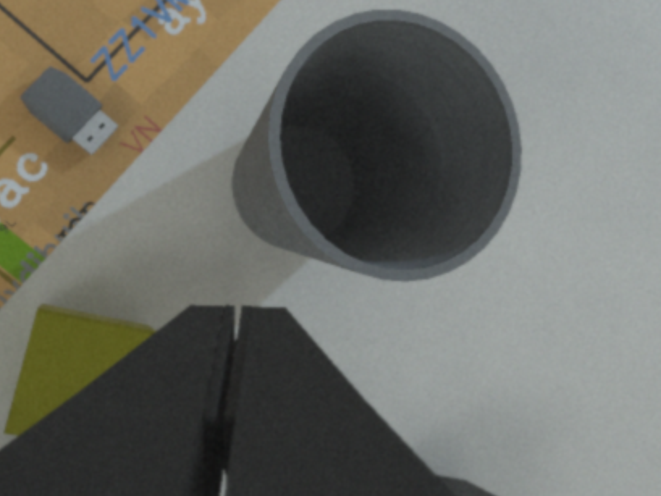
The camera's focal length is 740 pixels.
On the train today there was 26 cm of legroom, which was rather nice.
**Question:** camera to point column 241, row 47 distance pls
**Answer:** 28.4 cm

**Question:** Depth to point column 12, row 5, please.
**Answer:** 25.6 cm

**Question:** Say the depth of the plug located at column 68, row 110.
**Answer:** 25.4 cm

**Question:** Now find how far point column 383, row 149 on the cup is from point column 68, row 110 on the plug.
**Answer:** 11.3 cm

